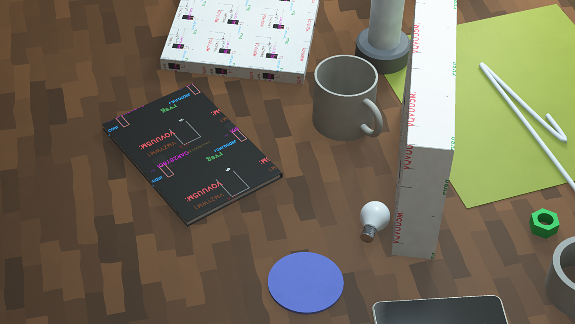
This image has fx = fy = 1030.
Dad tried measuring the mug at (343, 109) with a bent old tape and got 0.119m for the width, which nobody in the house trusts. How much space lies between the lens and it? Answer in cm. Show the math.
Actual span ~ 8.6 cm
Opposite edges: (313, 101), (376, 94)
Span in pixels = sqrt((376 - 313)**2 + (101 - 94)**2) = 63 px
Depth = focal length * actual span / span in pixels = 1030 * 8.6 / 63 = 140.6 cm
